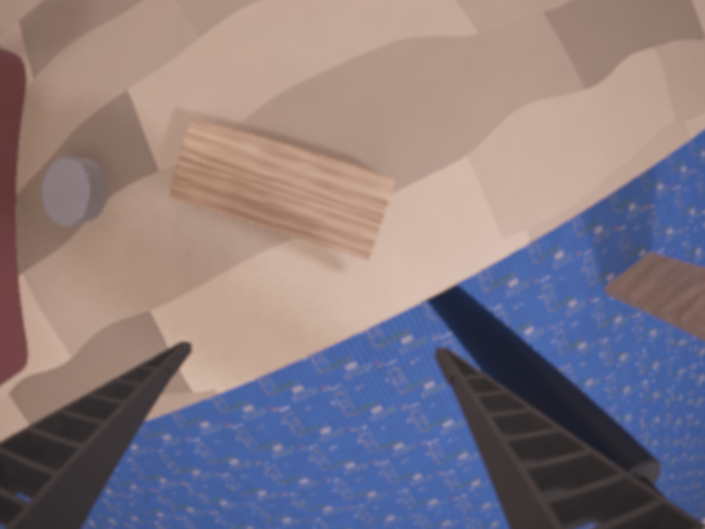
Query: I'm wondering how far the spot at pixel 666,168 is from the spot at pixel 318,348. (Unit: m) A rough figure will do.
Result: 1.68
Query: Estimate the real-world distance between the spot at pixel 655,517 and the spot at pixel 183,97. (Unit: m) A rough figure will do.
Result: 0.26
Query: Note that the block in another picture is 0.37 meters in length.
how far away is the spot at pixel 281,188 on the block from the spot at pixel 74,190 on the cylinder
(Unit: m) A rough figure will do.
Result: 0.12
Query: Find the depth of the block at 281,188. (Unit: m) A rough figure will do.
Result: 0.17
